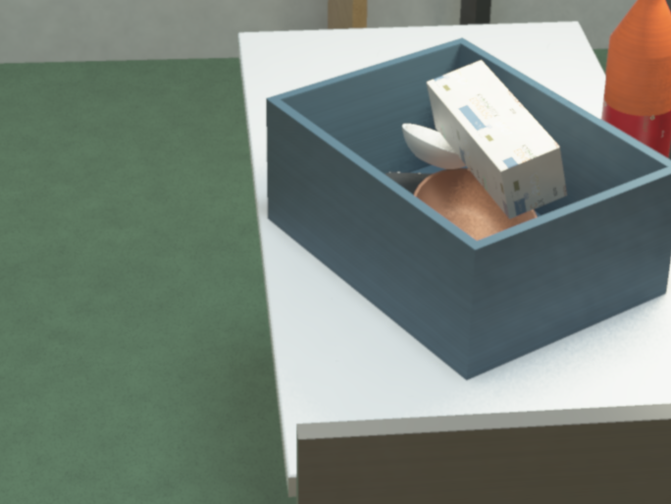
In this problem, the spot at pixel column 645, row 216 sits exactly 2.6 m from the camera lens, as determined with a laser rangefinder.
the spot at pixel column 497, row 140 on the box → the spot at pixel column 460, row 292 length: 0.3 m
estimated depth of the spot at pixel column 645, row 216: 2.6 m
